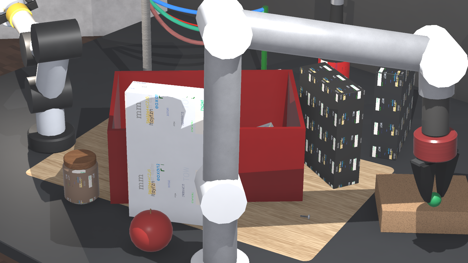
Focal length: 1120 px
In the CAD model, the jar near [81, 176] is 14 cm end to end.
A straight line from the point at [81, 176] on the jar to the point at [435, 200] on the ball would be 89 cm long.
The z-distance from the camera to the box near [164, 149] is 270 cm.
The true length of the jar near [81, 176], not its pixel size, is 14 cm.
